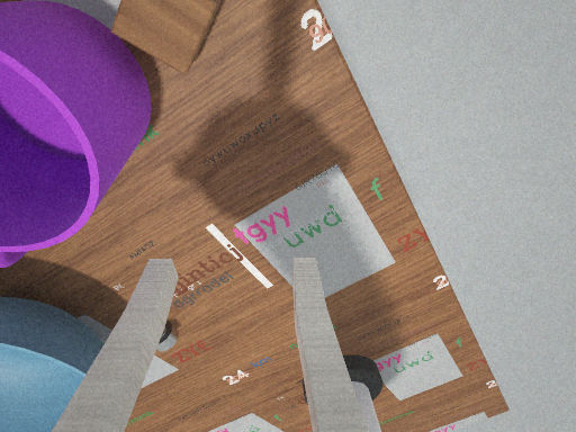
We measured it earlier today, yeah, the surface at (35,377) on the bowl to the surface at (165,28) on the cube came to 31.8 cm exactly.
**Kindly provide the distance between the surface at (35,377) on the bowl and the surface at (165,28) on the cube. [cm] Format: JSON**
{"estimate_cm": 31.8}

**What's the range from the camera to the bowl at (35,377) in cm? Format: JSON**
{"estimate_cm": 28.9}

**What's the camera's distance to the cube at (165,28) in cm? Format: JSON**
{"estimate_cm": 13.4}

